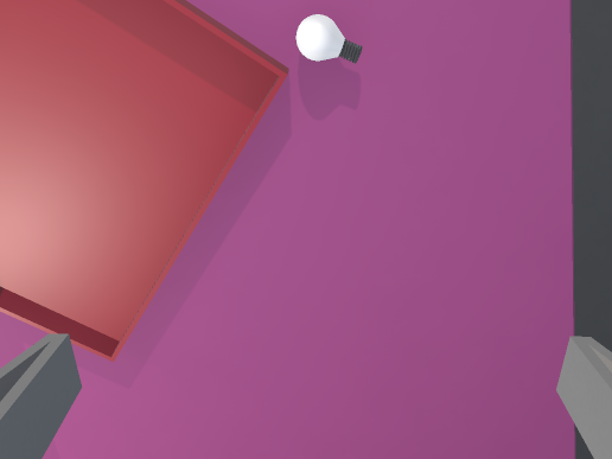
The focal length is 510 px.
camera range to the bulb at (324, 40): 30.3 centimetres
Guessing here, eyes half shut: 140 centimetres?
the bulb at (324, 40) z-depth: 30.3 centimetres
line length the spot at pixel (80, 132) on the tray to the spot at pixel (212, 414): 27.4 centimetres
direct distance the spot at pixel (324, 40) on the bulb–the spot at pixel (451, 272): 20.5 centimetres
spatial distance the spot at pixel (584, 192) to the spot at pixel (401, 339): 94.7 centimetres
